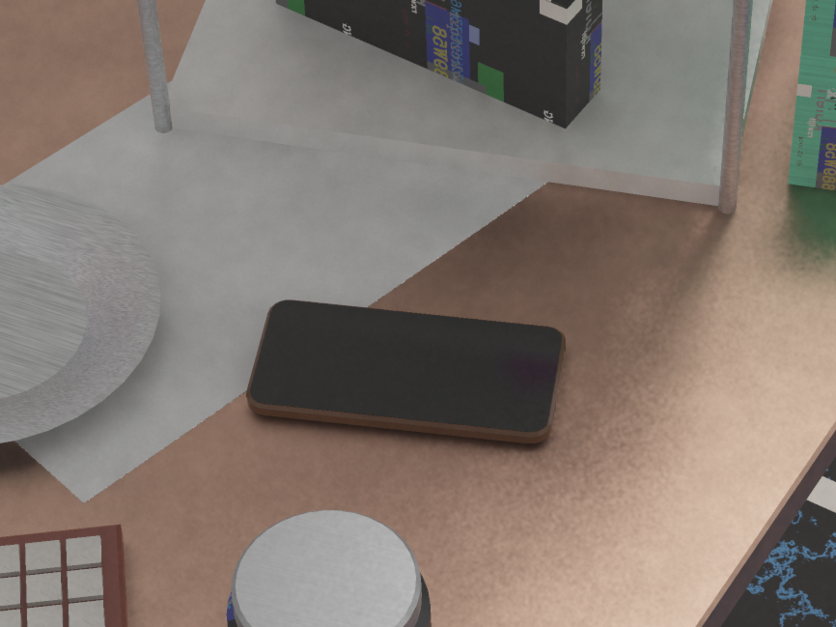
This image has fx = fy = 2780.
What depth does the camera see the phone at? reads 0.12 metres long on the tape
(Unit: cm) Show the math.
Real size ≈ 12.0 cm (as stated)
Opposite edges: (256, 354), (558, 387)
Apparent size = √((558 − 256)² + (387 − 354)²) = 304 px
Depth = focal length × real size / apparent size = 2780 × 12.0 / 304 = 109.7 cm
